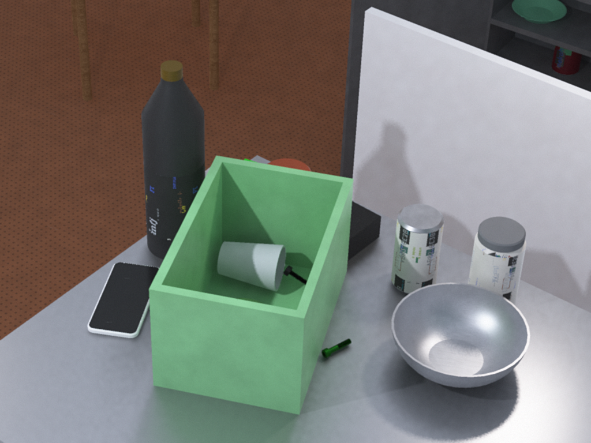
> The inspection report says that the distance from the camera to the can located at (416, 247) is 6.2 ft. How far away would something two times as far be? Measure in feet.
12.4 ft.
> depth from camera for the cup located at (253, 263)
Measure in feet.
6.2 ft.
